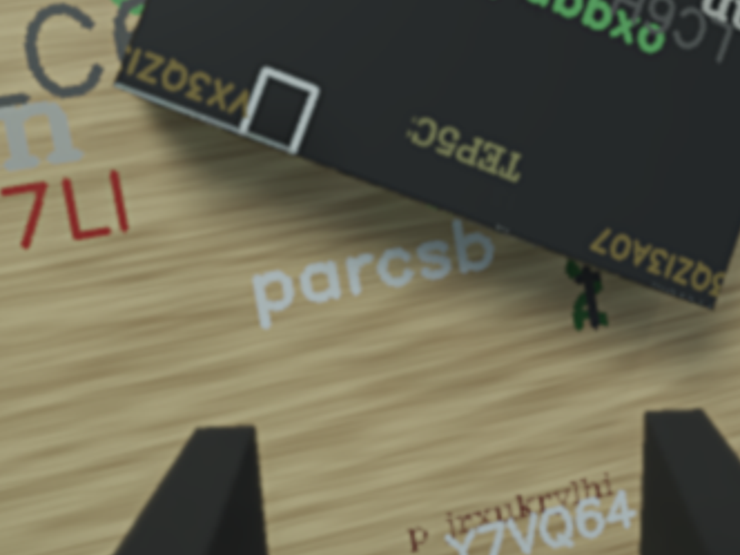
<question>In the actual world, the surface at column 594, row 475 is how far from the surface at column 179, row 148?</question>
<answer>Roughly 13.7 cm in a straight line.</answer>
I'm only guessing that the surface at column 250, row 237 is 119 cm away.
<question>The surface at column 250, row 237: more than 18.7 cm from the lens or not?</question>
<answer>yes</answer>
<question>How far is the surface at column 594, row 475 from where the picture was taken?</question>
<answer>Estimated at 23.8 cm.</answer>
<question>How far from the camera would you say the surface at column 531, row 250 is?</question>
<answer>About 22.9 cm from the camera.</answer>
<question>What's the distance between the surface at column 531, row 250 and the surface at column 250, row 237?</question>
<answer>Estimated: 7.2 cm.</answer>
